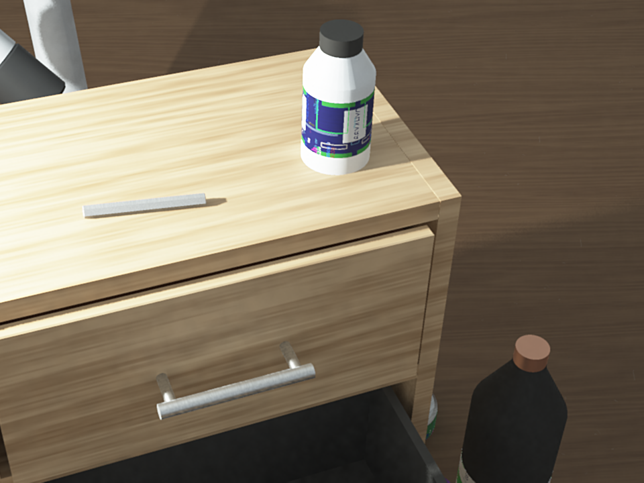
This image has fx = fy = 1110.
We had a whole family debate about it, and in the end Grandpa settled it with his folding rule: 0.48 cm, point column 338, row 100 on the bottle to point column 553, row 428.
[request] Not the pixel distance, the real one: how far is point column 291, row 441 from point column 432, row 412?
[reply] Approximately 34.1 cm.
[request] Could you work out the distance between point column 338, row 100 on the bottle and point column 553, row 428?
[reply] I think there's been a mix-up: it looks like 40.2 cm, not 0.48 cm.
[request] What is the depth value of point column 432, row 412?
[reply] Approximately 127.1 cm.
